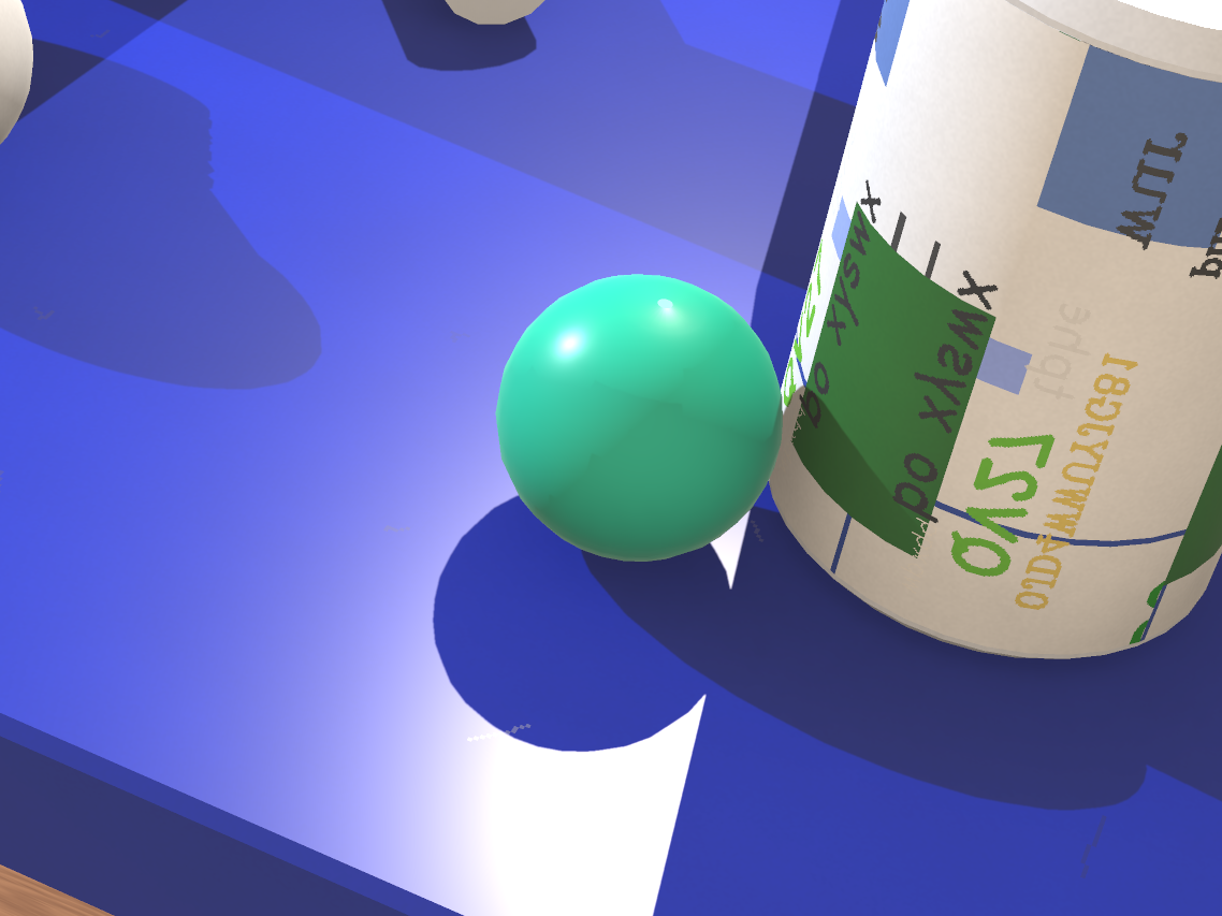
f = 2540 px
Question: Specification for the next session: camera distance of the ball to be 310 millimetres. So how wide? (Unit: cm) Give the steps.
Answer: Depth: about 37.1 cm
Endpoints: (496, 418), (782, 418)
Span in pixels = 782 - 496 = 286 px
Physical span = depth * span in pixels / focal length = 37.1 * 286 / 2540 = 4.2 cm
